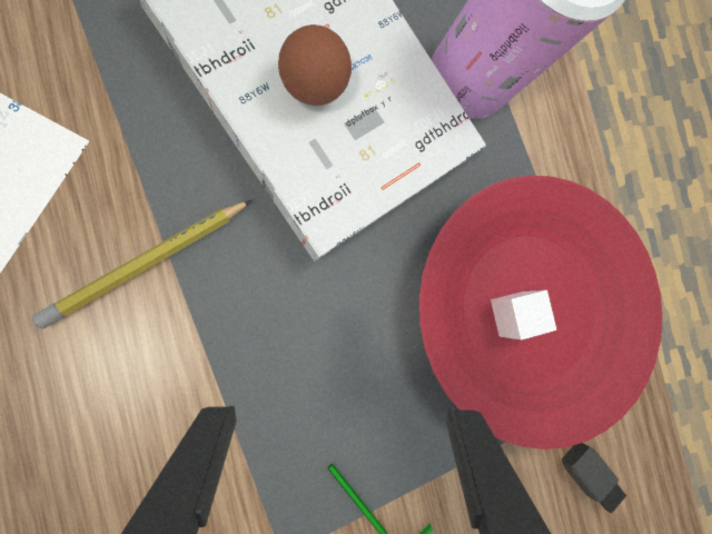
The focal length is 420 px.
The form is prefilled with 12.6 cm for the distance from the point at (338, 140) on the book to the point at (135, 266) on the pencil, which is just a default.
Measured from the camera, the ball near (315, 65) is 22.8 cm away.
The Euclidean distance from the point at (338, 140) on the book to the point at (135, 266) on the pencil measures 14.8 cm.
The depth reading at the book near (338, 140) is 26.9 cm.
